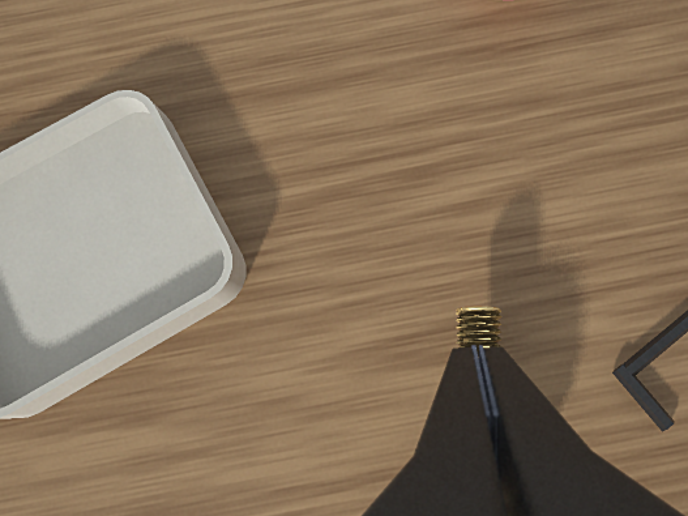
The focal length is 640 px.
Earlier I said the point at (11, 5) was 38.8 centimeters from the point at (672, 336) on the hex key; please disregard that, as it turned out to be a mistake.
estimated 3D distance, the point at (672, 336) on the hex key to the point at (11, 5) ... 30.8 centimeters
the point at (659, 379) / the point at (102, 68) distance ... 25.7 centimeters
